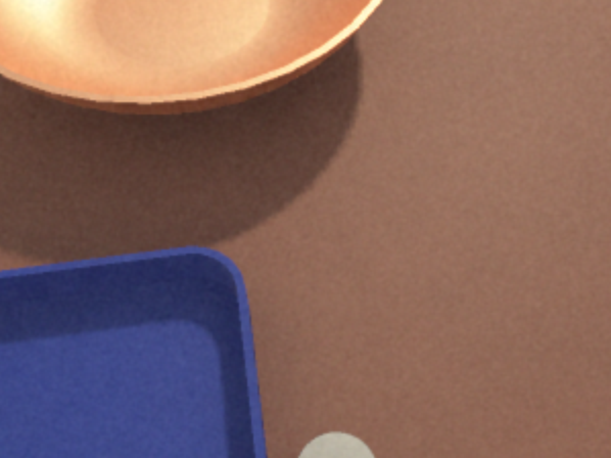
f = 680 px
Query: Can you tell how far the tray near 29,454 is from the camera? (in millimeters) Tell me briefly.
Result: The camera is 208 mm from the tray near 29,454.
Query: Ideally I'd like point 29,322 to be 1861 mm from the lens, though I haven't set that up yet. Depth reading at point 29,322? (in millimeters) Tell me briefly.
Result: The depth is 232 mm.
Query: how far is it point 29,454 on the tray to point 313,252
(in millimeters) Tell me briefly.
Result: I'd say 115 mm.
